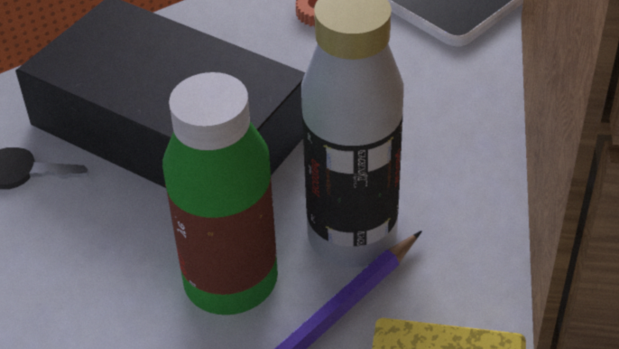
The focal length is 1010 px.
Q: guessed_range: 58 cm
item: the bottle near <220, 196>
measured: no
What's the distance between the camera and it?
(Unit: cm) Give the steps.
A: Physical size: about 4.1 cm
Edge pixels: (168, 199), (271, 187)
Size in the image = sqrt((271 - 168)^2 + (199 - 187)^2) = 104 px
Distance from the camera = focal length * physical size / size in the image = 1010 * 4.1 / 104 = 39.8 cm
